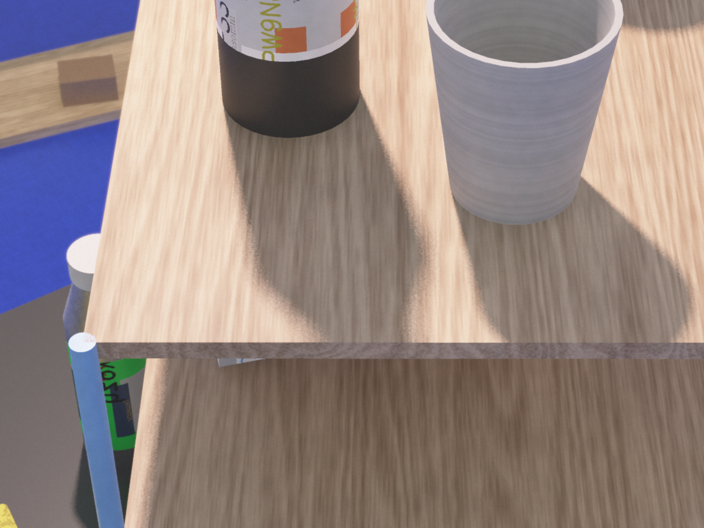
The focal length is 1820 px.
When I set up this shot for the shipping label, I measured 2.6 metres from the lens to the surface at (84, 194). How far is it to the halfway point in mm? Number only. 1300
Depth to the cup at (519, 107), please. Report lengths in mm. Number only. 684
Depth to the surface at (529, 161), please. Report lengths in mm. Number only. 706
